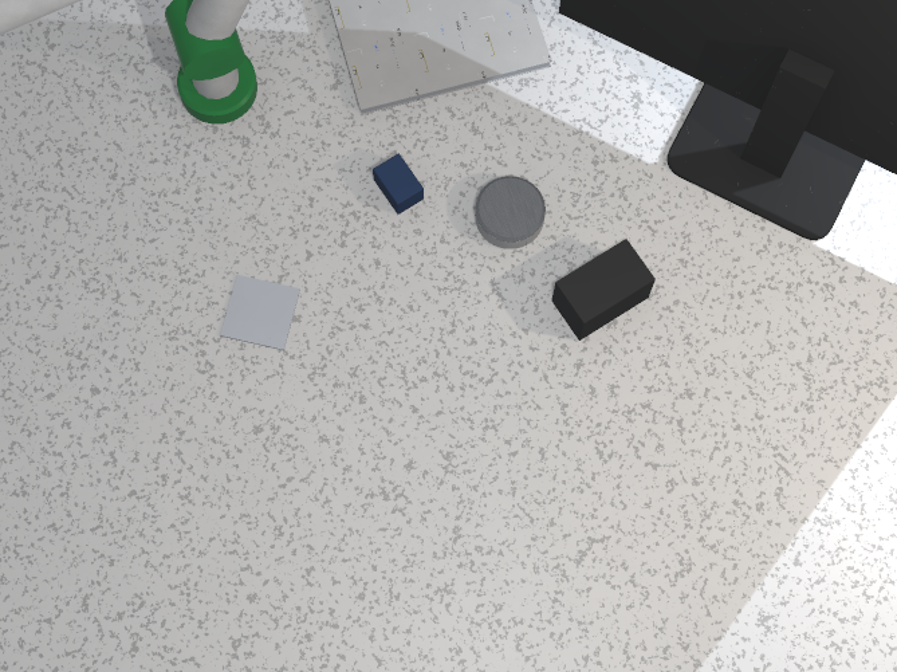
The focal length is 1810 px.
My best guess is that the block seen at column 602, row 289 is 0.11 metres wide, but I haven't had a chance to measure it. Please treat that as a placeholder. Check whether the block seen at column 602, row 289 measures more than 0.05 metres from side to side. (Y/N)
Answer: Y
